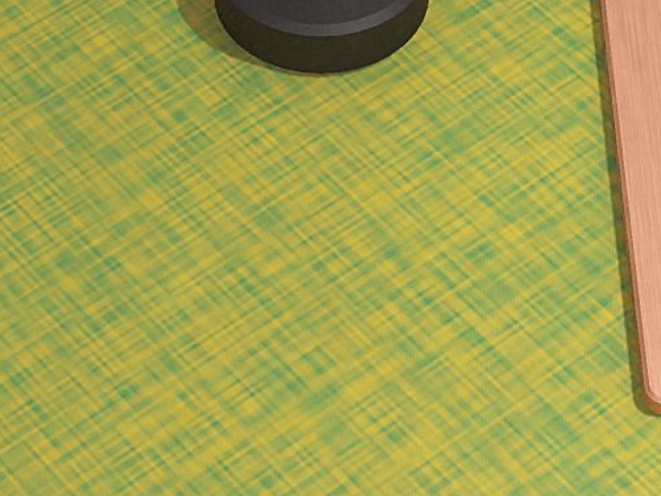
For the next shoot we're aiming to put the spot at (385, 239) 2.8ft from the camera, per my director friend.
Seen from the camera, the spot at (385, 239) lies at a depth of 4.5ft.
